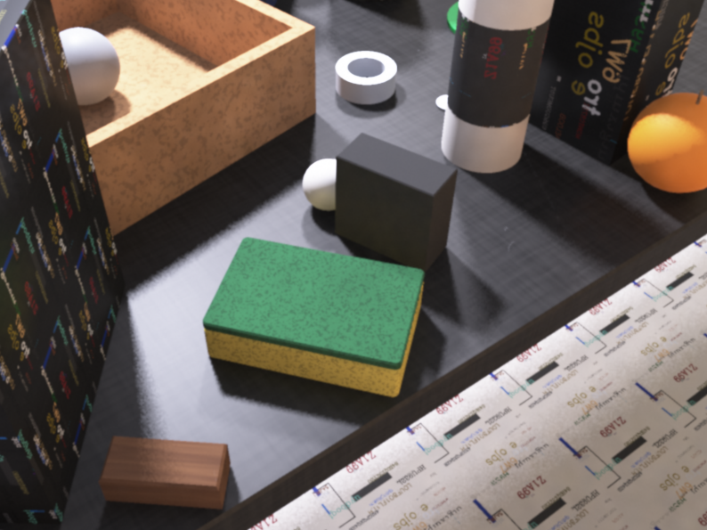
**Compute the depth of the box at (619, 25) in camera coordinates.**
53.6cm

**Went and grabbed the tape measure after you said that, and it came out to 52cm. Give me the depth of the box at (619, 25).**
52cm

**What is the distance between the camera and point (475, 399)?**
136.4cm

